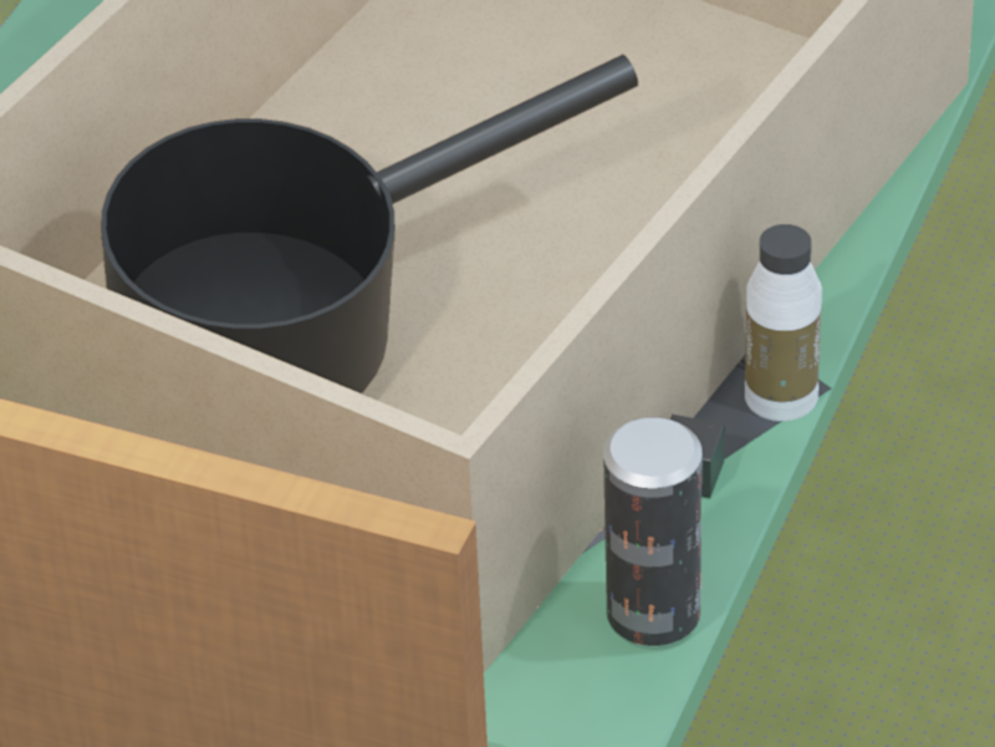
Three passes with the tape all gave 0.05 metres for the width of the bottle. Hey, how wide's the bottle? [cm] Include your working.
True size = 5.0 cm (as stated)
Answer: 5.0 cm
